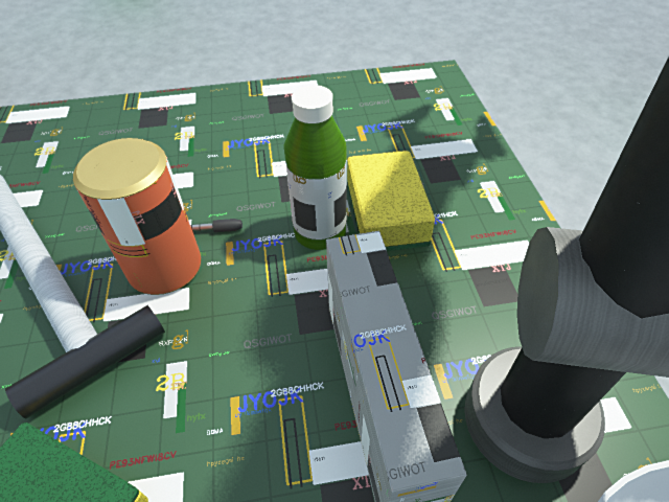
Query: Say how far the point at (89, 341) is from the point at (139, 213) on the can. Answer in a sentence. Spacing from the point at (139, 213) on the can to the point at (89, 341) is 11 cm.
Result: The straight-line distance between the point at (139, 213) on the can and the point at (89, 341) is 11 cm.
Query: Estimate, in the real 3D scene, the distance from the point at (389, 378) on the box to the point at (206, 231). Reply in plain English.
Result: Straight-line distance, the point at (389, 378) on the box to the point at (206, 231): 27.6 cm.
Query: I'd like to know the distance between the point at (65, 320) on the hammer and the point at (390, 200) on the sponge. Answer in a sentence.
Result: In the real scene, the point at (65, 320) on the hammer and the point at (390, 200) on the sponge are separated by 29.7 cm, point to point.
